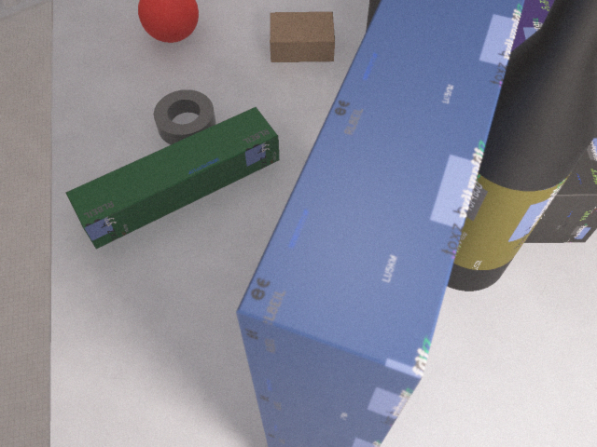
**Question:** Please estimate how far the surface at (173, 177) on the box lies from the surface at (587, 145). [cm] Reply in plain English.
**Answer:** Approximately 32.3cm.

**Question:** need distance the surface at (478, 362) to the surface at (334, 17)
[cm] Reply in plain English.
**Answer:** They're about 41.7cm apart.

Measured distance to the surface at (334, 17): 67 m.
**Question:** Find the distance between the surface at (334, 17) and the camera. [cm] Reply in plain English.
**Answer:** 67 m can't be right. It looks like about 67.3cm.

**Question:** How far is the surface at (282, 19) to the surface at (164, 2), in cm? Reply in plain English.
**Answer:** Just about 12.3cm.

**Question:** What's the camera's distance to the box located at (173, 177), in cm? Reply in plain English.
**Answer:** Looks like 51cm.

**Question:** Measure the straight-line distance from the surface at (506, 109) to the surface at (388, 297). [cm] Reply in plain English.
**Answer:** Estimated: 20.8cm.

